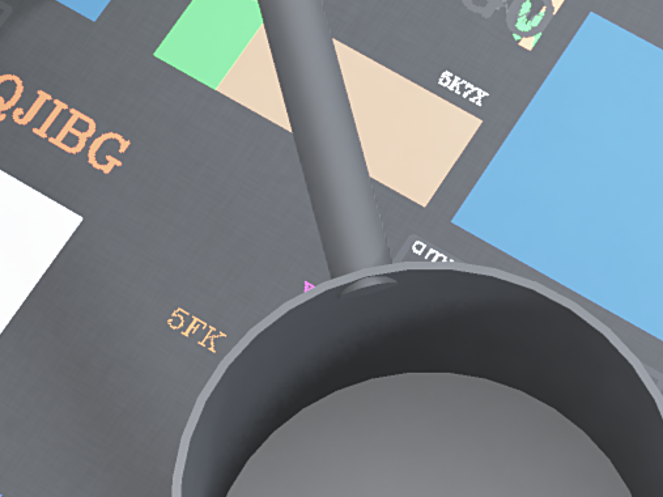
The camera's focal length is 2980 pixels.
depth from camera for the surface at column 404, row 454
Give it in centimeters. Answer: About 107.5 cm.
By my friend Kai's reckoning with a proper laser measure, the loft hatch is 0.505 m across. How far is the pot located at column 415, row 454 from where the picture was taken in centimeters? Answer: About 107.5 cm.
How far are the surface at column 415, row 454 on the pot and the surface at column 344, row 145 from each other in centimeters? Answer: About 12.7 cm.
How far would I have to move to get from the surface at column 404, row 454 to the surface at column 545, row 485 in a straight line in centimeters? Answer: About 5.2 cm.
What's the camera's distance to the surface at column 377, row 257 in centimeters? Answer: About 100.8 cm.
